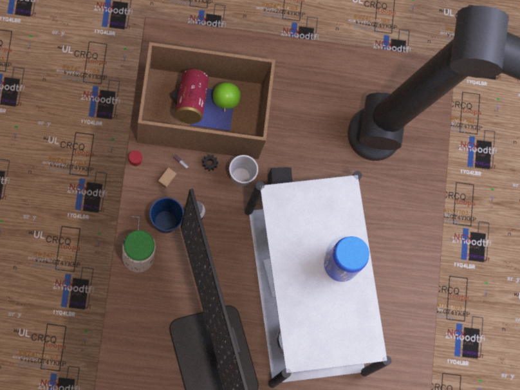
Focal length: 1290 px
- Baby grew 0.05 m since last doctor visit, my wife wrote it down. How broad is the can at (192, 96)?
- 0.07 m
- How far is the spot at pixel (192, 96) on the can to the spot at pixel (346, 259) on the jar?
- 0.6 m
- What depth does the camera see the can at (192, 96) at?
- 3.05 m
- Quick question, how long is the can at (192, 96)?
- 0.13 m
